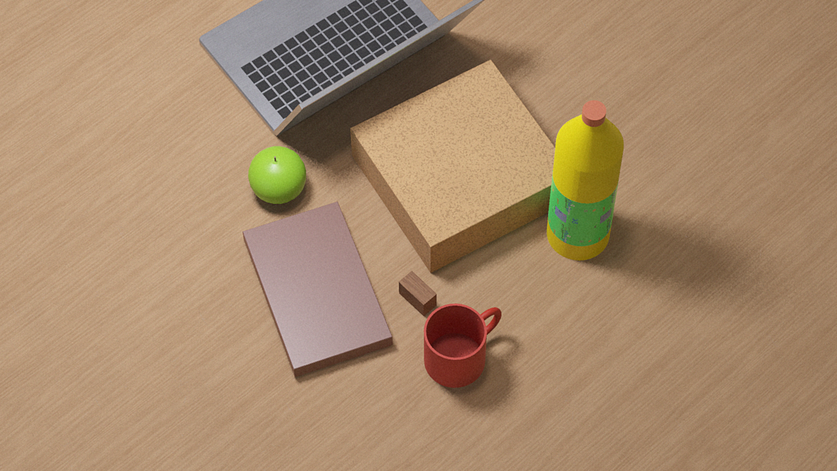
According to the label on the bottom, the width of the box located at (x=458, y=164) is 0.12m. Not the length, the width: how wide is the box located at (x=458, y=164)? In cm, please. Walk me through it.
Physical size = 12.0 cm (as stated)
There's nothing to calculate: the width is 12.0 cm.
